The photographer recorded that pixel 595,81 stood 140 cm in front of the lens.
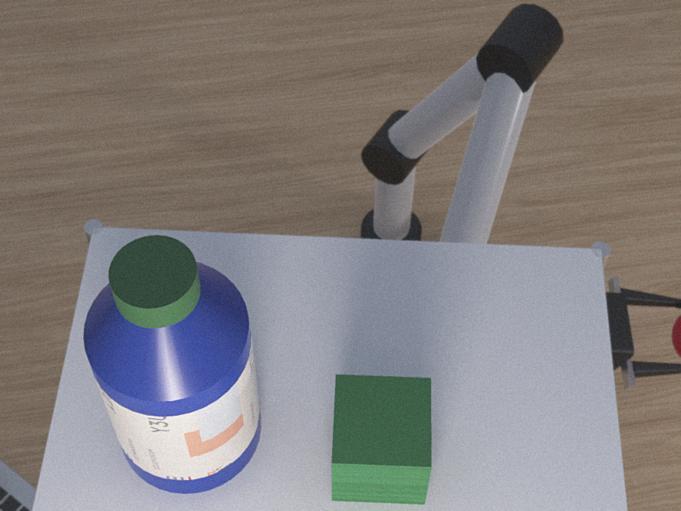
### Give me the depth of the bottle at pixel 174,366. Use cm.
38 cm

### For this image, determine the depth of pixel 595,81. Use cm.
140 cm

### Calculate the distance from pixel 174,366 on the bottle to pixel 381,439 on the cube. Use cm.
9 cm

